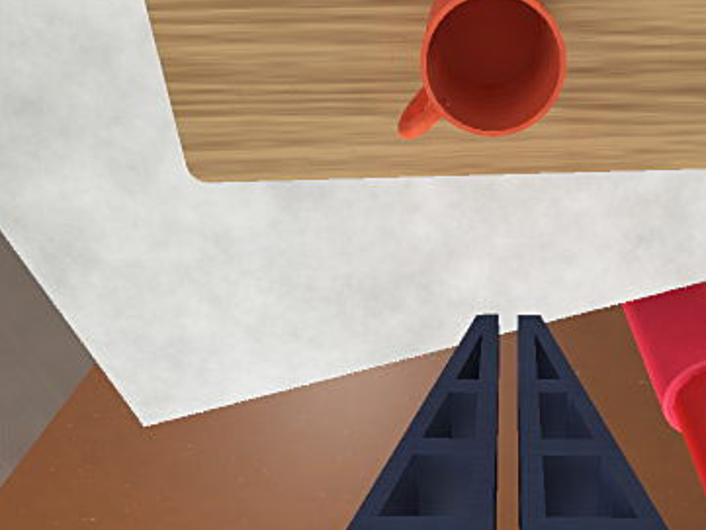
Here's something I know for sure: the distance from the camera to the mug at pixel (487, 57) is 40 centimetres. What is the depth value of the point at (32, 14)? around 44 centimetres
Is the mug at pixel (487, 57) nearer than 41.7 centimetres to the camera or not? yes
